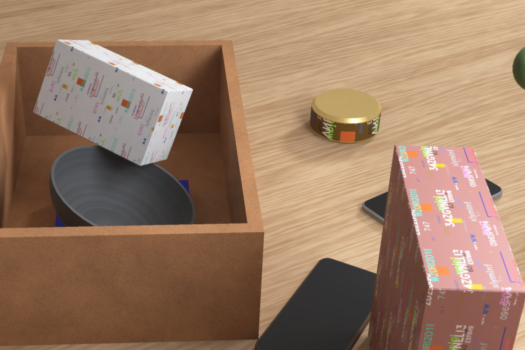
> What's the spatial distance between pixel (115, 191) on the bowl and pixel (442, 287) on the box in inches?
Around 17.4 in
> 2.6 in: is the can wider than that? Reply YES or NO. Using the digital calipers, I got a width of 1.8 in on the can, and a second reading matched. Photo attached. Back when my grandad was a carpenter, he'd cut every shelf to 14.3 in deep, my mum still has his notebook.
NO
